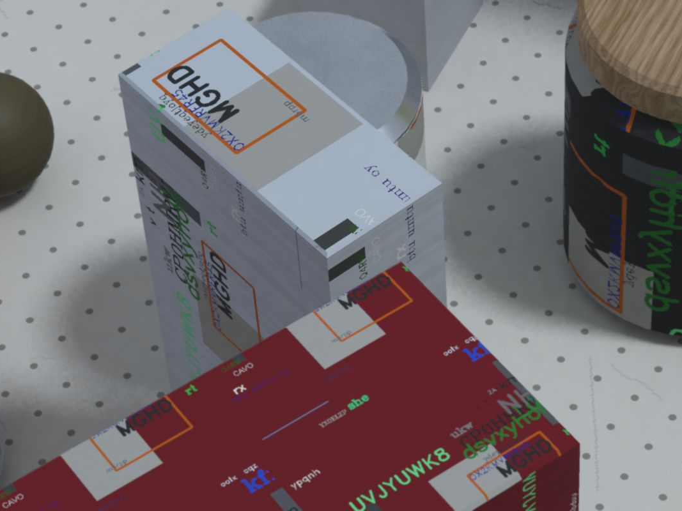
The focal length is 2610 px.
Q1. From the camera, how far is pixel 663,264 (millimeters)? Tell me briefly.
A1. About 809 mm.

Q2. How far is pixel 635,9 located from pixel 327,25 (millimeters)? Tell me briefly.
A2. It comes to 93 mm.

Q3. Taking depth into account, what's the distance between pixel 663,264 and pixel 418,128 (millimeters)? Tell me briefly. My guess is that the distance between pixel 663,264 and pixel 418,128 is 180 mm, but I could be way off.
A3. That's roughly 103 mm.

